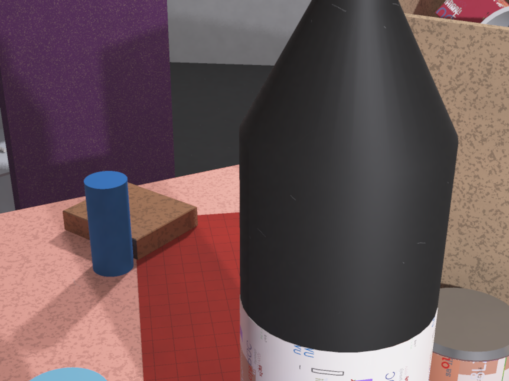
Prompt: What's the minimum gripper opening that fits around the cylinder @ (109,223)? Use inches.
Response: 1.3

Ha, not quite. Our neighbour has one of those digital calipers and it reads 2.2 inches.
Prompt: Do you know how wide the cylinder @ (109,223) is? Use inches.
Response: 2.2

